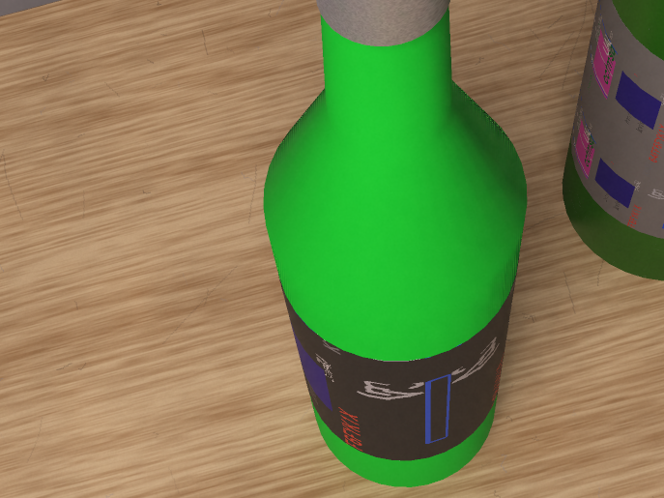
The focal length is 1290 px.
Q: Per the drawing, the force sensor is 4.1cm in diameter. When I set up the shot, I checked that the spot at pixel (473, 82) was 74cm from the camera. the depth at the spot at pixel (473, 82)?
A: 74cm from the camera.
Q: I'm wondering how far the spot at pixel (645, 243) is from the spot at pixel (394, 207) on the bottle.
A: I get 27.8cm.
